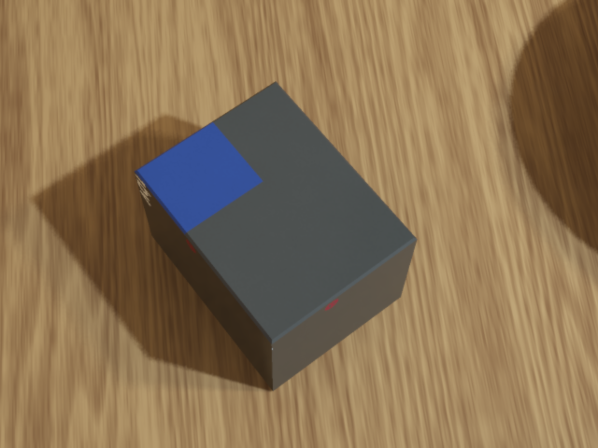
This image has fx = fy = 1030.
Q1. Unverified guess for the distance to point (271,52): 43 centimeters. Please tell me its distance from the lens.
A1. Somewhere near 38.9 centimeters.

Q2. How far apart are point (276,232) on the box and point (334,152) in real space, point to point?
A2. My estimate is 3.2 centimeters.

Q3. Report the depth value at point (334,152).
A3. Its depth is about 31.5 centimeters.

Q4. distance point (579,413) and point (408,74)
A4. My estimate is 13.8 centimeters.

